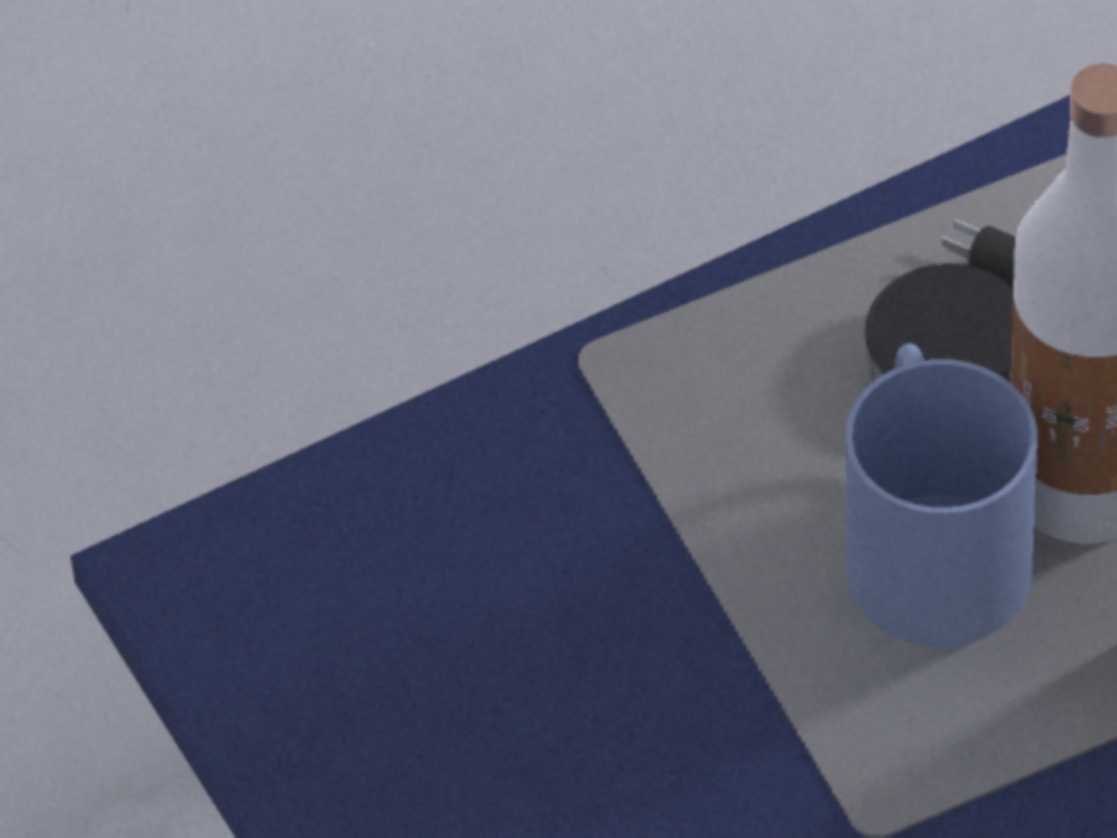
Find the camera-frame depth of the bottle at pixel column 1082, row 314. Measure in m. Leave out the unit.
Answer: 2.87
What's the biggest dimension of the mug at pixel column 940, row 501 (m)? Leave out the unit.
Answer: 0.14
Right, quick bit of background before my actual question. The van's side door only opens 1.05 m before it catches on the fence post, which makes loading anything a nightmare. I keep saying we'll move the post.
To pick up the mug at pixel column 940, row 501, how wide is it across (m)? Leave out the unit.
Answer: 0.09
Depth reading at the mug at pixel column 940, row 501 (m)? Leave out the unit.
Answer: 3.02
